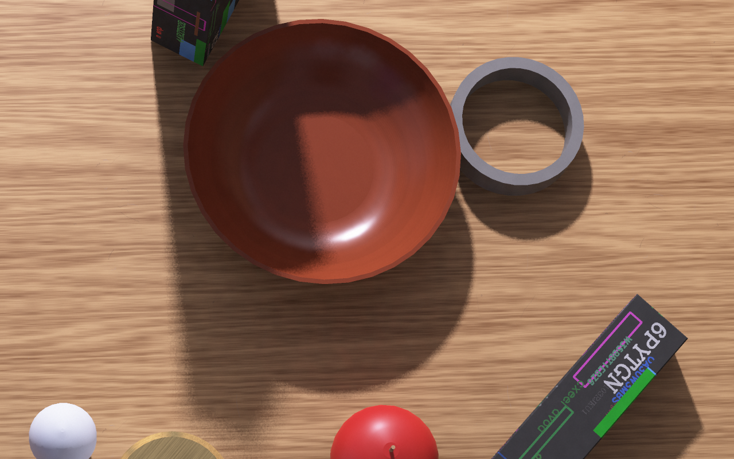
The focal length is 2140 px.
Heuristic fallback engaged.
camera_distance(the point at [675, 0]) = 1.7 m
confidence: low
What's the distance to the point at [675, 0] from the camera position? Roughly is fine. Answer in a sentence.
It's about 1.5 m away.

